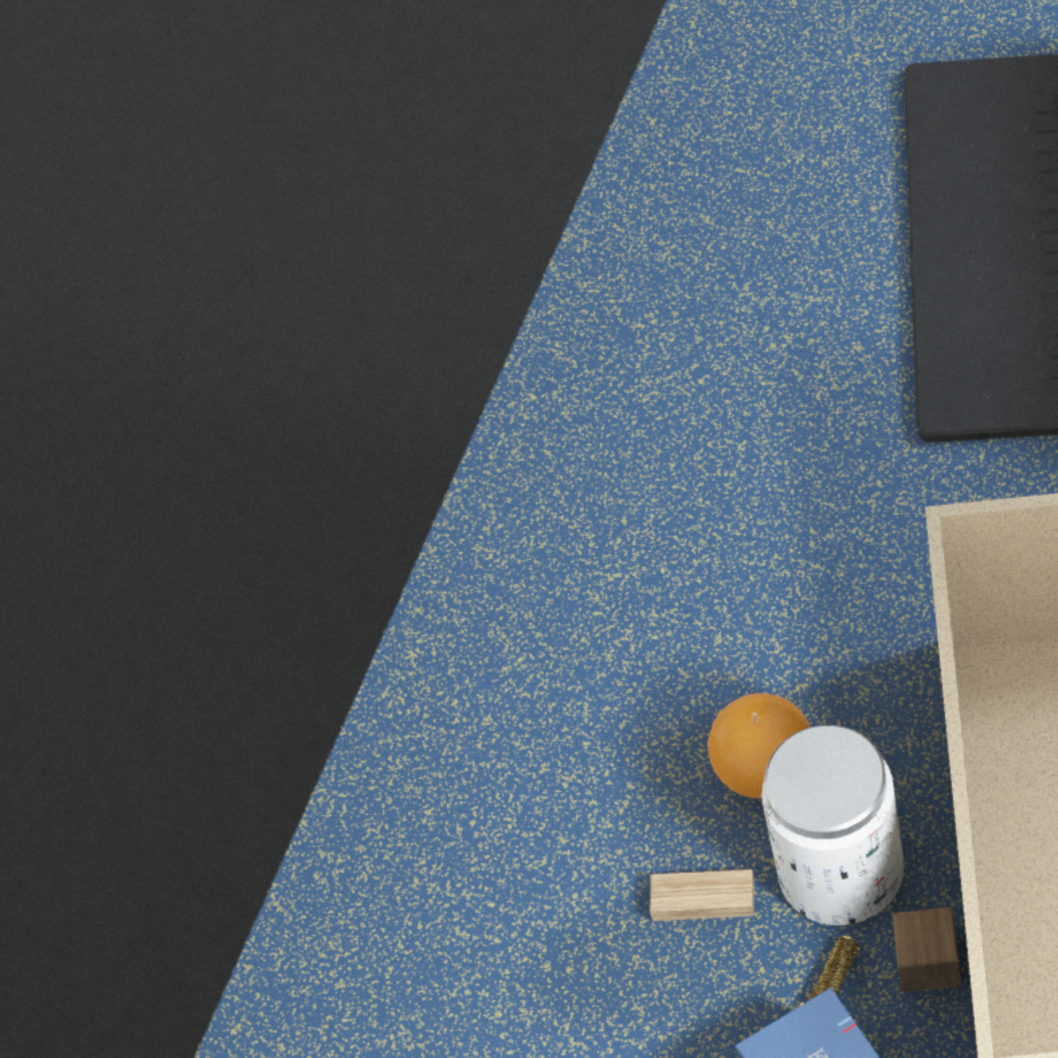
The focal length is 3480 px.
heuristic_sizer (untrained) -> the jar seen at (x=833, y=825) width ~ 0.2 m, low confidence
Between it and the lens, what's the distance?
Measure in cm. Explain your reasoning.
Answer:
True span ≈ 8.1 cm
Opposite edges: (769, 834), (896, 816)
Apparent span = sqrt((896 - 769)^2 + (834 - 816)^2) = 128 px
Distance = focal length * true span / apparent span = 3480 * 8.1 / 128 = 220.2 cm
